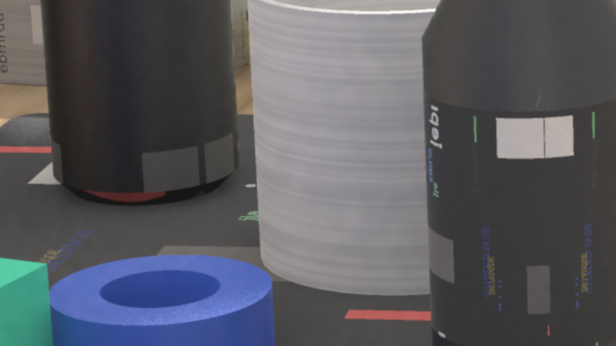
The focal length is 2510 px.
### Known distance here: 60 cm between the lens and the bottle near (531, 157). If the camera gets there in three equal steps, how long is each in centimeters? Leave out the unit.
20

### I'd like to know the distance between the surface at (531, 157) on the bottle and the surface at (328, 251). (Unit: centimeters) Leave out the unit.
12.6

